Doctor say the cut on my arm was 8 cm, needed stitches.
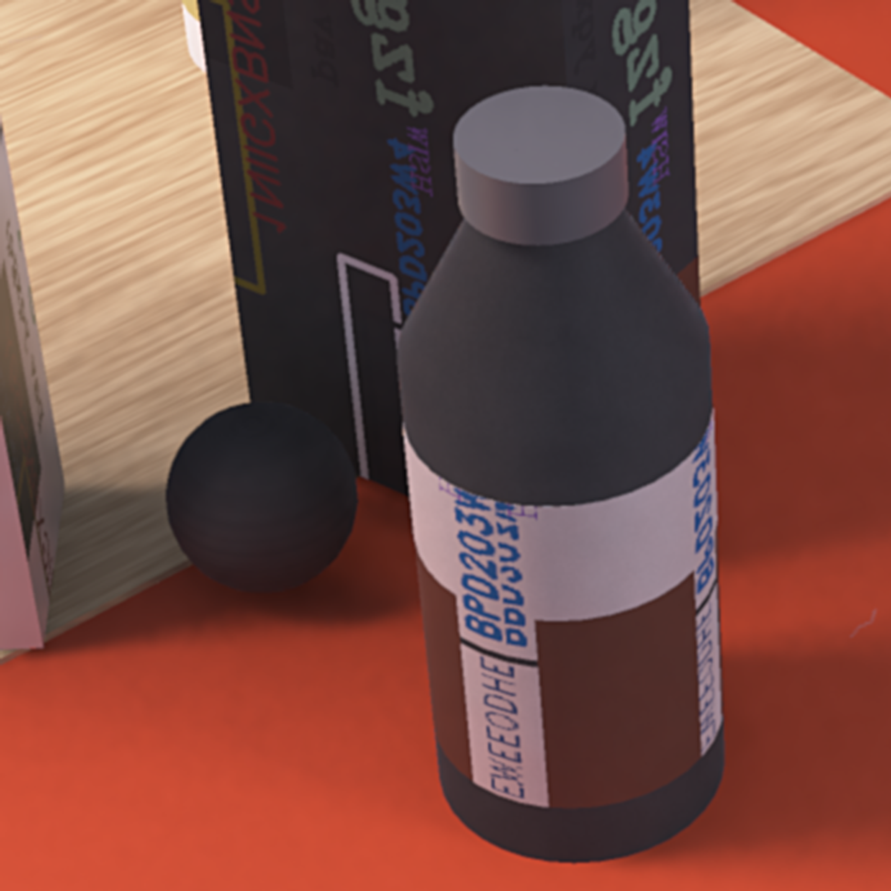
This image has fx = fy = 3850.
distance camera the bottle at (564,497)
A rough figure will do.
The scene depth at the bottle at (564,497) is 69 cm.
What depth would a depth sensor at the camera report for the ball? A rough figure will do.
The ball is at a depth of 78 cm.
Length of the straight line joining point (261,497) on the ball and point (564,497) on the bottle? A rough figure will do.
Straight-line distance, point (261,497) on the ball to point (564,497) on the bottle: 11 cm.
